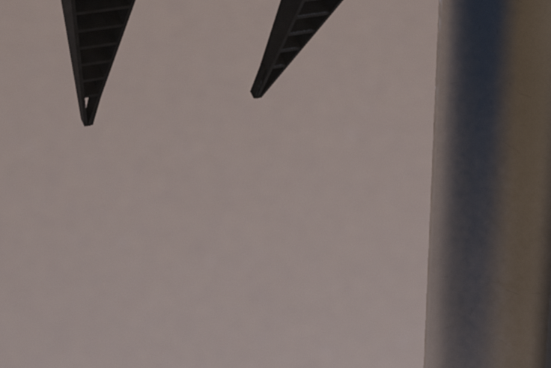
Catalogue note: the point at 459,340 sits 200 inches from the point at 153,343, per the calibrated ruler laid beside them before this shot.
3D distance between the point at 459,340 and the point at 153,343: 200 inches
